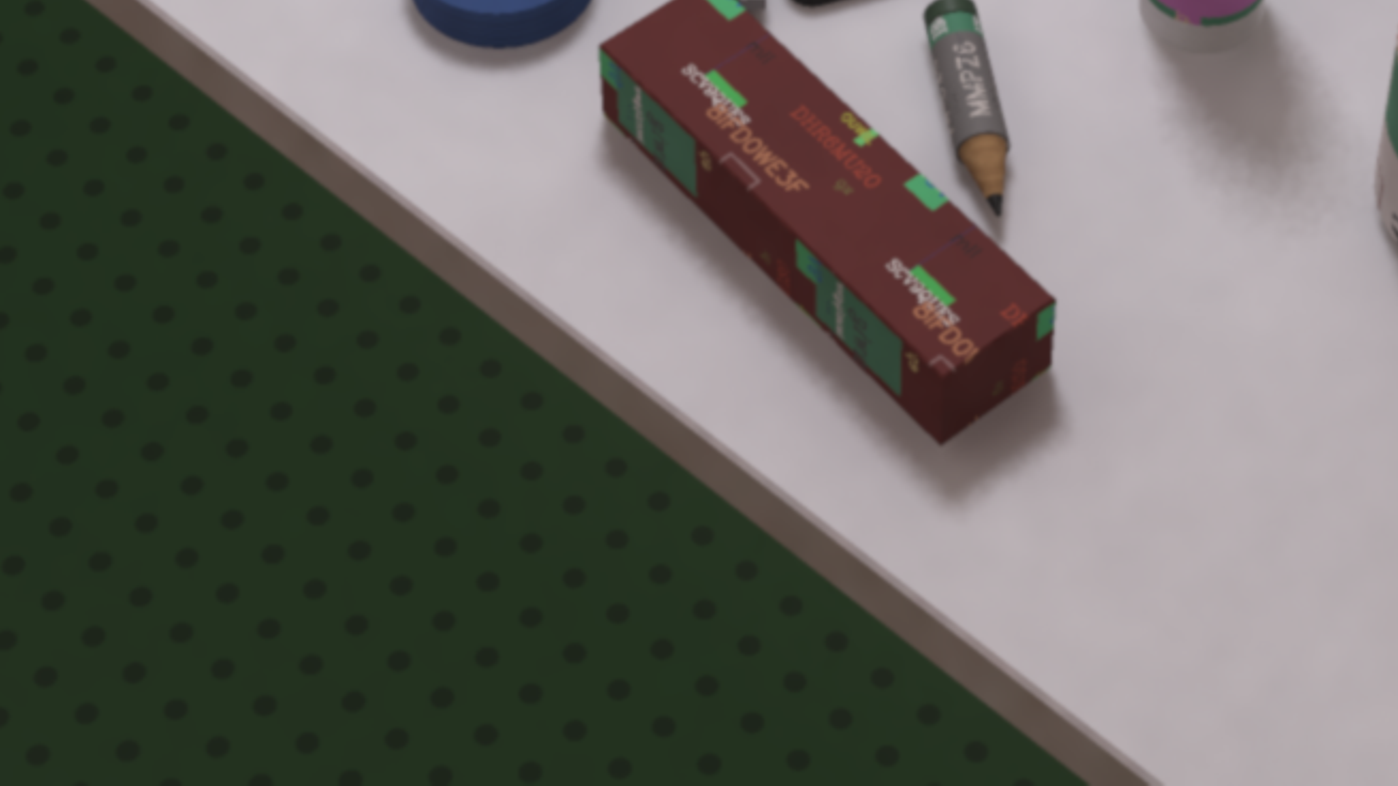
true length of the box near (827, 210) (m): 0.18
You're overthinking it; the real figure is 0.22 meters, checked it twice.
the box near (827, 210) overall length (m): 0.22
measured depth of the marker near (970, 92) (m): 1.63
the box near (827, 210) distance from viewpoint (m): 1.56
